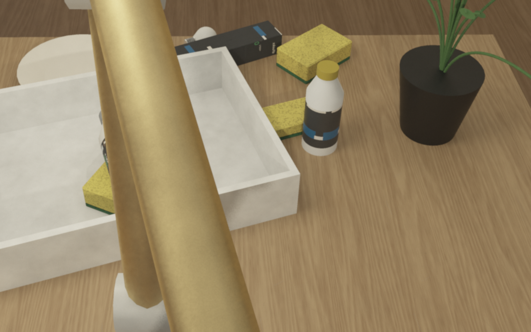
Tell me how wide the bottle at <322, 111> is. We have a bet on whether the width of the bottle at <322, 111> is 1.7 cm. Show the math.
Depth ≈ 100.8 cm
Endpoints: (305, 106), (341, 109)
Size in pixels = sqrt((341 - 305)^2 + (109 - 106)^2) = 36 px
Focal length ≈ 720 px
Actual size = depth * size in pixels / focal length = 100.8 * 36 / 720 = 5.0 cm
